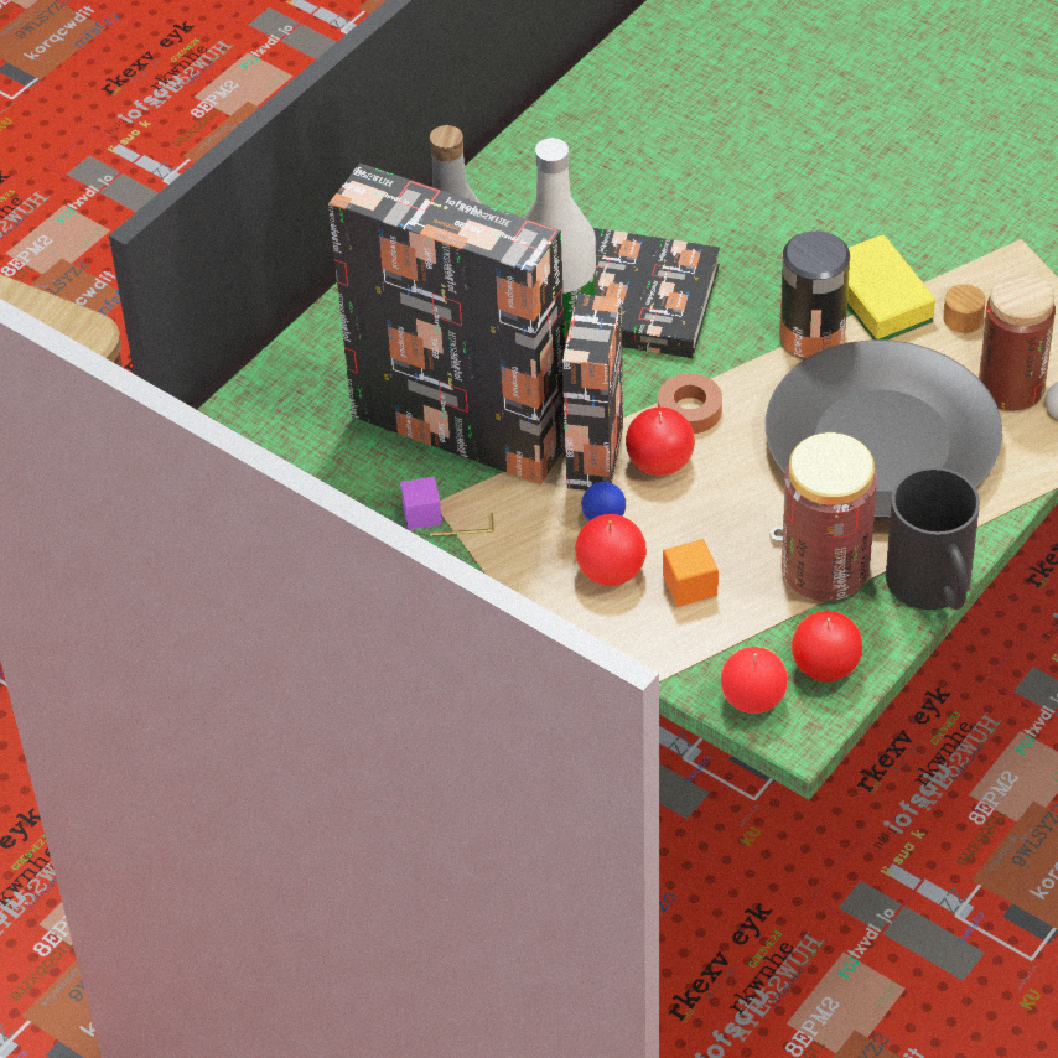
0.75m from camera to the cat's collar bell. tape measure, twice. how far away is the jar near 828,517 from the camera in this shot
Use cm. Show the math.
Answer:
True size ≈ 8.1 cm
Edge pixels: (783, 513), (872, 520)
Apparent size = √((872 - 783)² + (520 - 513)²) = 89 px
Focal length ≈ 3240 px
Distance = focal length × true size / apparent size = 3240 × 8.1 / 89 = 294.9 cm
